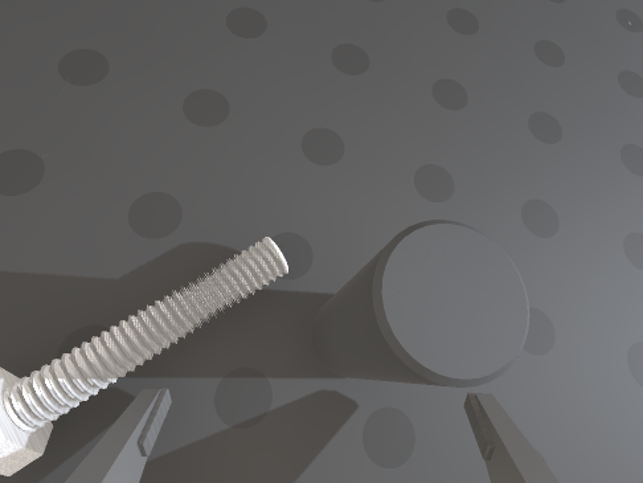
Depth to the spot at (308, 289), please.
0.15 m

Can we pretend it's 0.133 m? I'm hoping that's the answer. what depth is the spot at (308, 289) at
0.15 m

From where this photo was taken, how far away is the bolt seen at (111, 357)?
0.116 m

